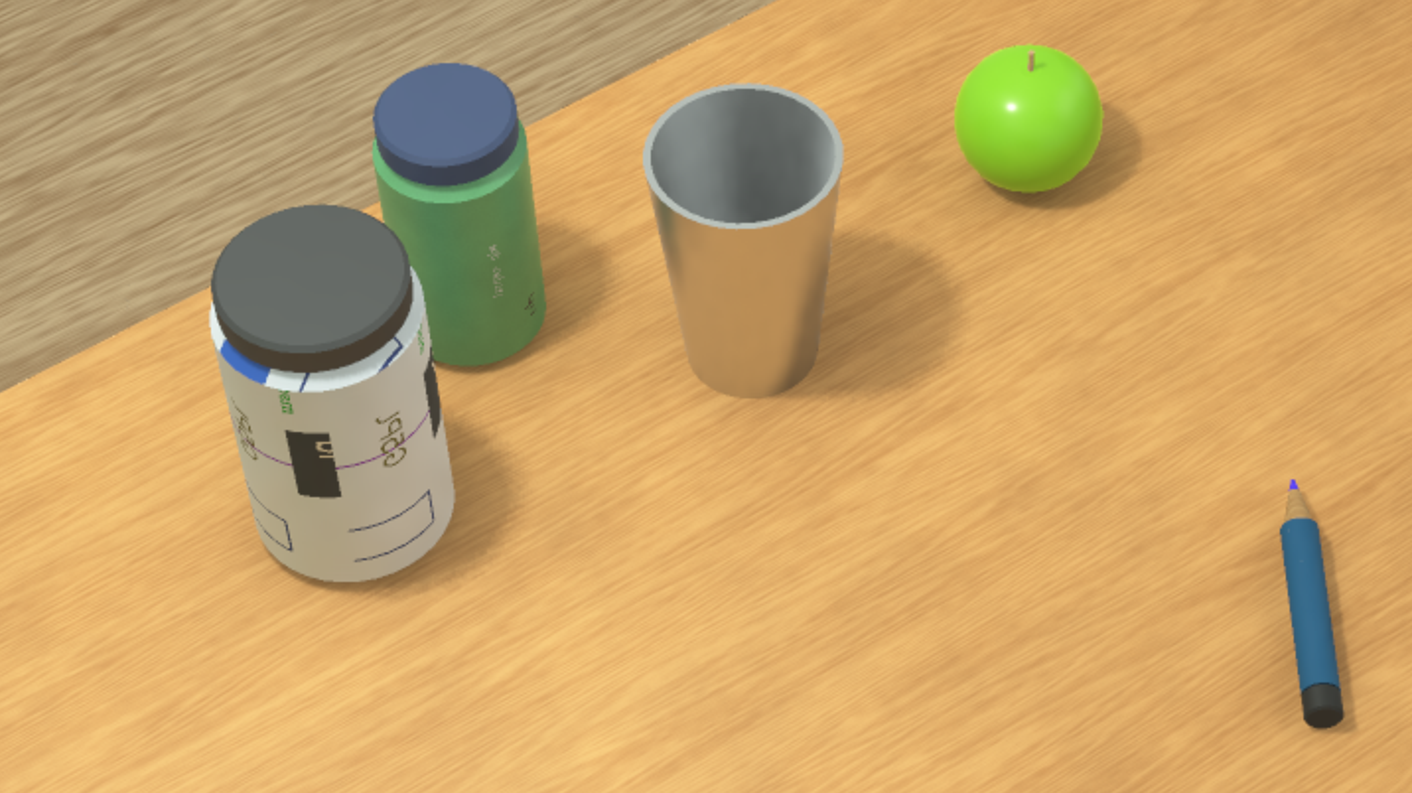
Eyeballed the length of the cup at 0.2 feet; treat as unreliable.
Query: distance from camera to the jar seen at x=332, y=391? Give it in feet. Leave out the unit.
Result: 4.2
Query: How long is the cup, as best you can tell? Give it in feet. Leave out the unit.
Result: 0.4
